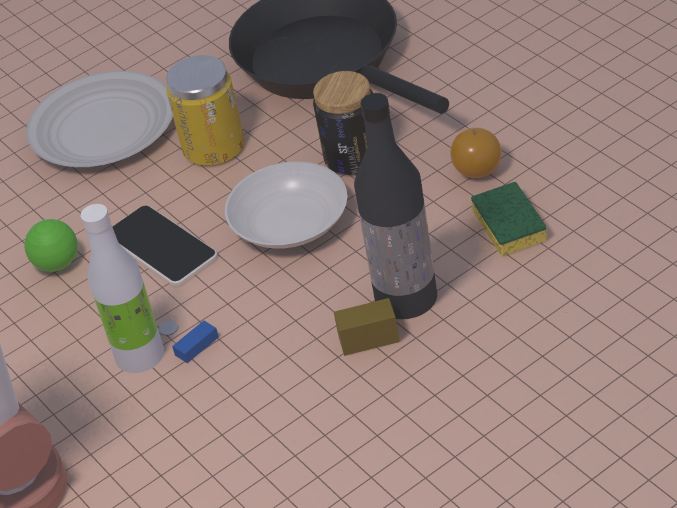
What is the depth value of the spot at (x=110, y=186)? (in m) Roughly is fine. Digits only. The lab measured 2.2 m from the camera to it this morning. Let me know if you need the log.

2.2

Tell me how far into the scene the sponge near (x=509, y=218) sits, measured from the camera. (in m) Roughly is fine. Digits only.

2

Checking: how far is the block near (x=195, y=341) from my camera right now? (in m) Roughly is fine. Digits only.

1.9

